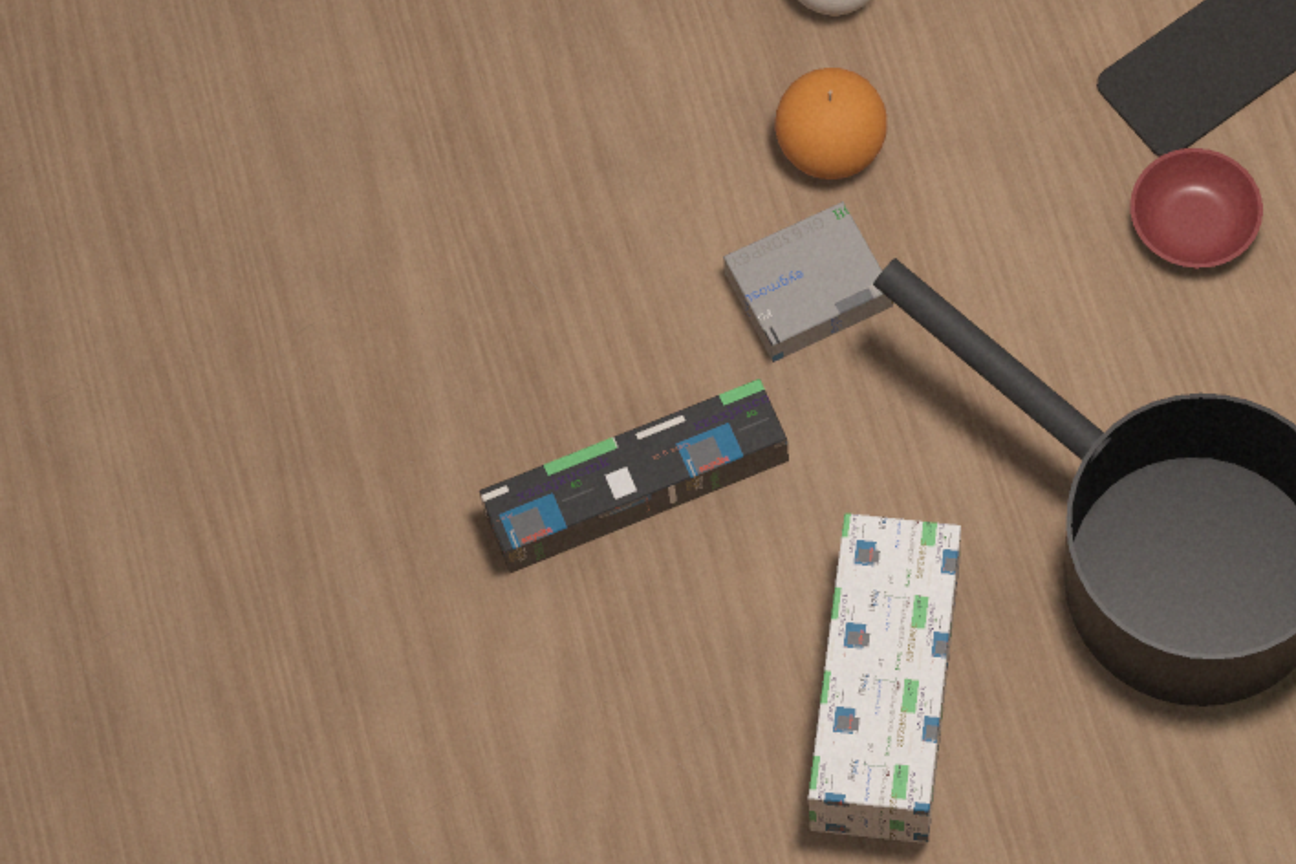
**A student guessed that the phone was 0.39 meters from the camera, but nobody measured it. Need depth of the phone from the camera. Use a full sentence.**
The scene depth at the phone is 2.52 meters.

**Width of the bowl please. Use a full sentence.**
The width across the bowl works out to 0.09 meters.

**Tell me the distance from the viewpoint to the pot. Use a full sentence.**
Relative to the camera, the pot sits at a depth of 2.37 meters.

